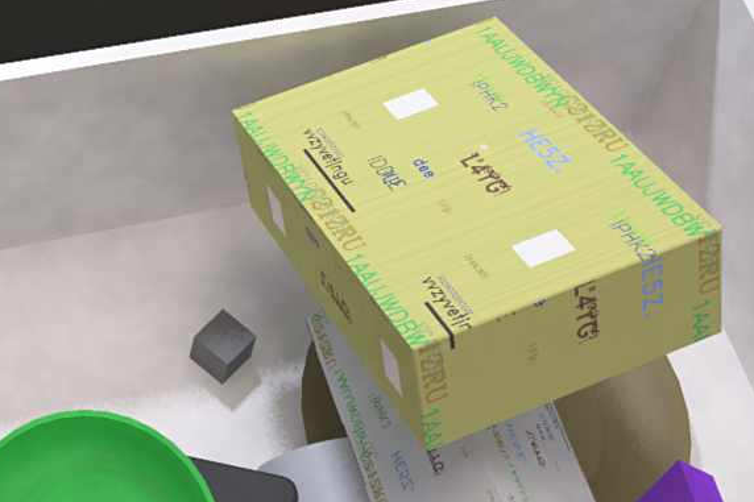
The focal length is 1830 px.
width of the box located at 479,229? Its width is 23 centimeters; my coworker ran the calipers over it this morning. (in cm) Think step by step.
True size ≈ 23.0 cm (as stated)
No estimate is needed, so the answer is 23.0 cm.
